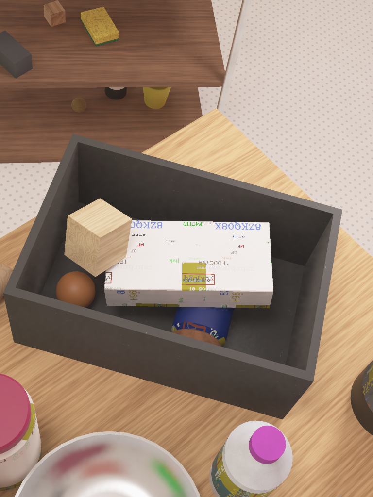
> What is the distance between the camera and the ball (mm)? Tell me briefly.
Estimated at 769 mm.
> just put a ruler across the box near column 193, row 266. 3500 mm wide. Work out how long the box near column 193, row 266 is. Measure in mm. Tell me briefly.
I make the box near column 193, row 266 about 159 mm.
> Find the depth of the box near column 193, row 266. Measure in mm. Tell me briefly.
Estimated at 738 mm.
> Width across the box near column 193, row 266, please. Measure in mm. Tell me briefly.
It looks closer to 90 mm, so I'd double-check that 3500 mm.
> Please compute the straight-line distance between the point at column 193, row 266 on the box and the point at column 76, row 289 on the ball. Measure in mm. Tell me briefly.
Somewhere around 131 mm.
